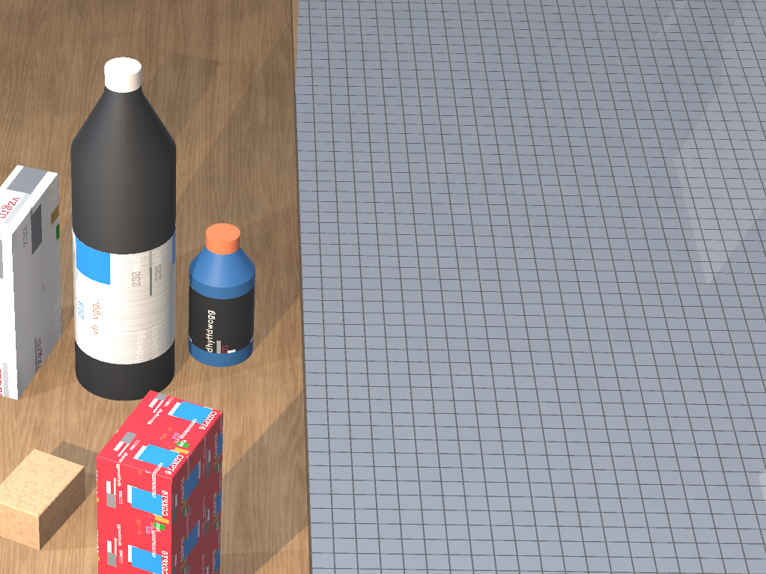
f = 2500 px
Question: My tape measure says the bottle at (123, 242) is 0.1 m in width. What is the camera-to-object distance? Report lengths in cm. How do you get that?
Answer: Physical size = 10.0 cm (given)
Edge pixels: (73, 229), (175, 229)
Size in pixels = 175 - 73 = 102 px
Distance from the camera = focal length * physical size / size in pixels = 2500 * 10.0 / 102 = 245.1 cm
